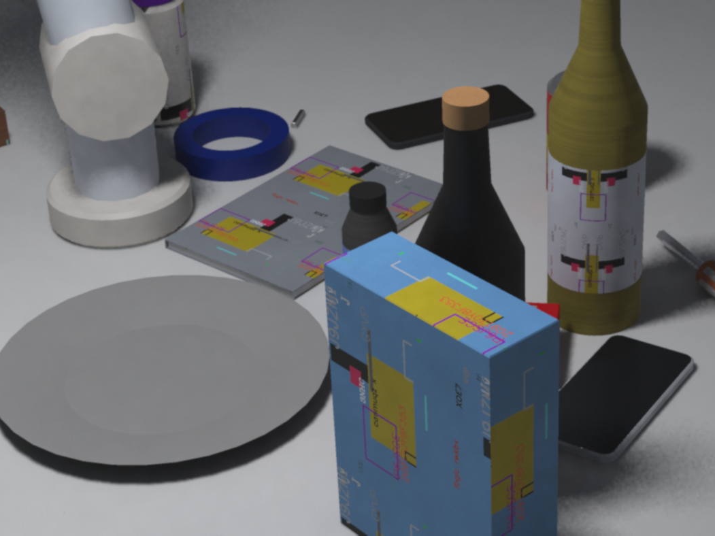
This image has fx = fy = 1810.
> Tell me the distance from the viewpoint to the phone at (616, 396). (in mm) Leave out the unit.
1371
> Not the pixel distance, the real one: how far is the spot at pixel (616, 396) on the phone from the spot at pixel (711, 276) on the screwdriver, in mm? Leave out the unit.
174
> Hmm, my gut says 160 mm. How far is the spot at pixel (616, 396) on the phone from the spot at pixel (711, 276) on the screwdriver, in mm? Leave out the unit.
174
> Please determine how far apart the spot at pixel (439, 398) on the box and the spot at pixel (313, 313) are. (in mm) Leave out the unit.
405
